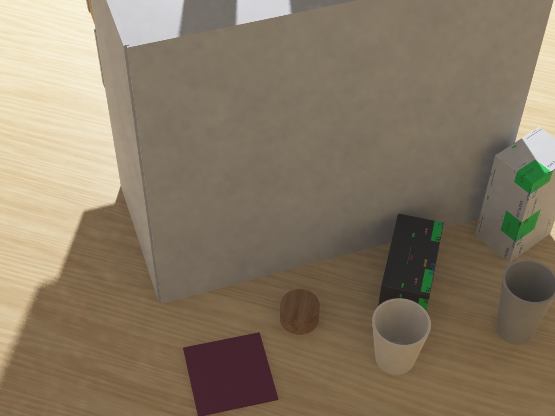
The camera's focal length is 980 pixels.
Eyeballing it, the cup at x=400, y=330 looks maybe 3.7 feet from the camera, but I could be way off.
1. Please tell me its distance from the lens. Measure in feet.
The camera is 4.1 feet from the cup at x=400, y=330.
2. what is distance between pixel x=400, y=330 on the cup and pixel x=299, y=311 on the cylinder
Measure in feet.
0.4 feet or so.
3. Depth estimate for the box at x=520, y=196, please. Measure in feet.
The depth is 4.2 feet.
